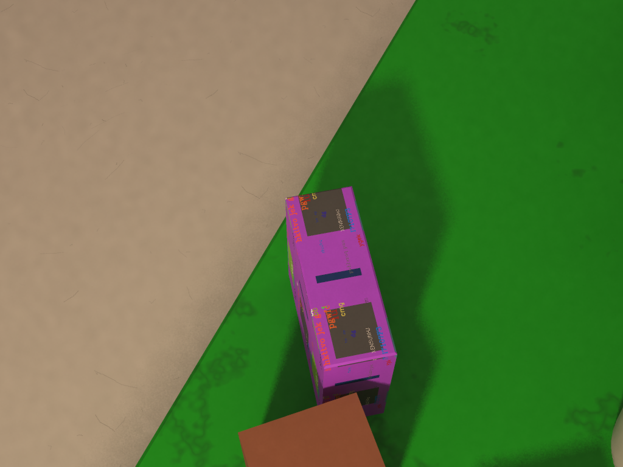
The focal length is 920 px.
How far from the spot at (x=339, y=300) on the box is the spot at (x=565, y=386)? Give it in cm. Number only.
13
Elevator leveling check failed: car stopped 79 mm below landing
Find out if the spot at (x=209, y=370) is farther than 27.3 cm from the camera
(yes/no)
yes
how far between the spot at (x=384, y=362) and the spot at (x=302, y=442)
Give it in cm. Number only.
4.4
